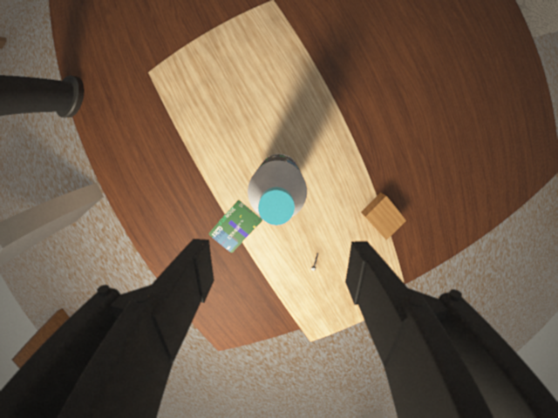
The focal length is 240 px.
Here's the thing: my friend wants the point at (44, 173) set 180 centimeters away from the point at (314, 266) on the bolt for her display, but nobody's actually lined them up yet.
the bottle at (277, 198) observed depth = 18.9 centimeters
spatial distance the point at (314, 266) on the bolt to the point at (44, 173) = 216.2 centimeters
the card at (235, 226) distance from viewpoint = 39.4 centimeters
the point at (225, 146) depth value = 35.5 centimeters
